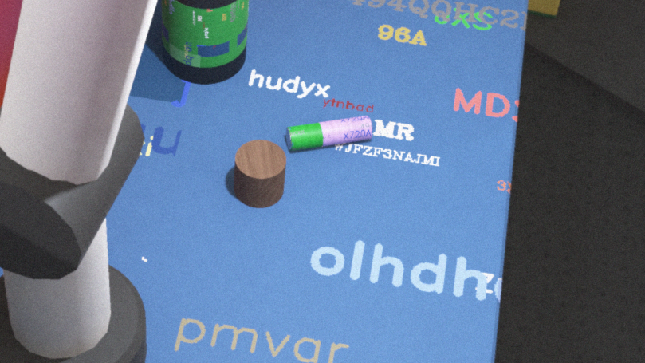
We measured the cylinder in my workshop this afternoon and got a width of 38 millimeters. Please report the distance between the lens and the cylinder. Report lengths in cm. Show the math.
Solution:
True span ~ 3.8 cm (as stated)
Edge pixels: (234, 172), (285, 175)
Span in the image = sqrt((285 - 234)**2 + (175 - 172)**2) = 51 px
Focal length ~ 1610 px
Distance from the camera = focal length * true span / span in the image = 1610 * 3.8 / 51 = 120.0 cm
